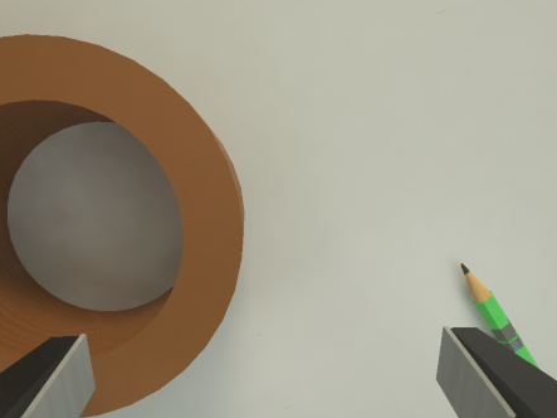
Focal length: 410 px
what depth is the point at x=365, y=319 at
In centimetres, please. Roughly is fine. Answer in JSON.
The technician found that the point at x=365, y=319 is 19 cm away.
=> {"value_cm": 19}
